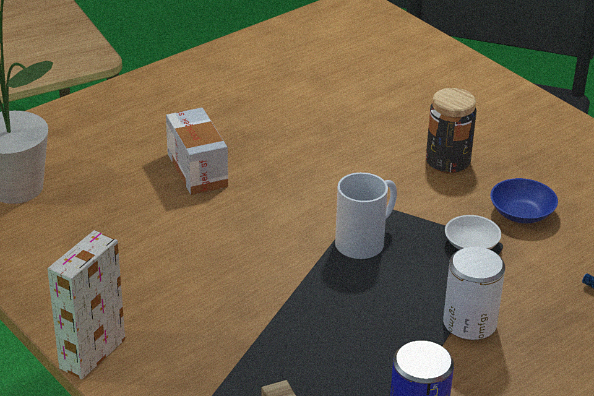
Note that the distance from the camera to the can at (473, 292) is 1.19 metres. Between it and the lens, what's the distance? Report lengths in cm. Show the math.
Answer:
Distance from the camera = 119.0 cm (given)
So the depth is 119.0 cm.
